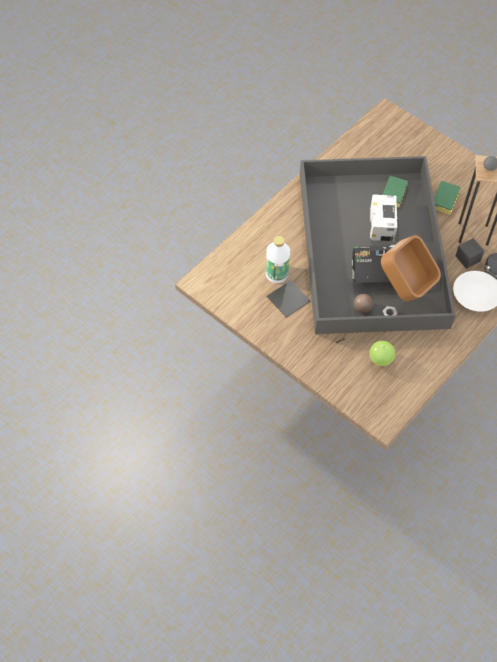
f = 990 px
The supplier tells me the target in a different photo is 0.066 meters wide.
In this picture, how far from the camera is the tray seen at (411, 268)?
About 2.9 meters.

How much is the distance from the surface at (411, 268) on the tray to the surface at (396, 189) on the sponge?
About 0.36 meters.

